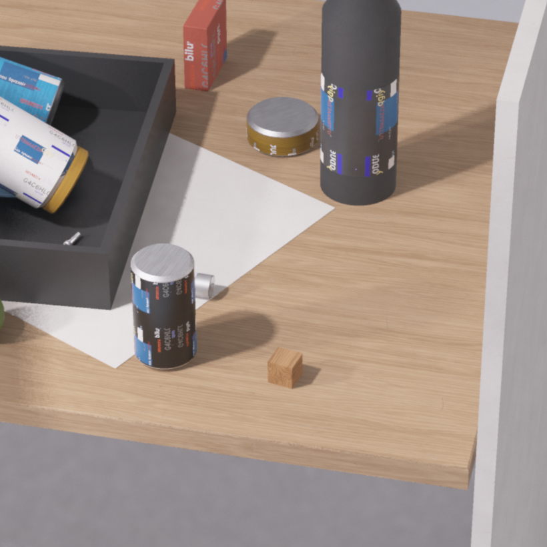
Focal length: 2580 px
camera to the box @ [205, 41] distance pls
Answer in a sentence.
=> The depth is 3.11 m.
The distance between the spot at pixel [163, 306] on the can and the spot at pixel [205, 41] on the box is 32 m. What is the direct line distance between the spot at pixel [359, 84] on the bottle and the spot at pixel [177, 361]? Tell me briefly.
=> About 0.39 m, straight-line.
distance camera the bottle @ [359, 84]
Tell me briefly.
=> Approximately 2.85 m.
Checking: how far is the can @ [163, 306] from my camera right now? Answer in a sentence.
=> Its depth is about 2.65 m.
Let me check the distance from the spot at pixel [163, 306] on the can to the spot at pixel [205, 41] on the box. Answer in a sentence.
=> It looks closer to 0.55 m, so I'd double-check that 32 m.
